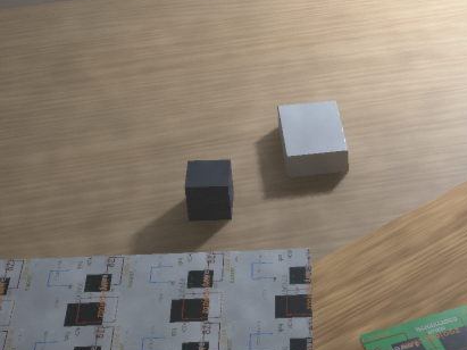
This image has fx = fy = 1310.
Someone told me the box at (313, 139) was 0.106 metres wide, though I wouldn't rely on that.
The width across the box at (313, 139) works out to 0.051 metres.
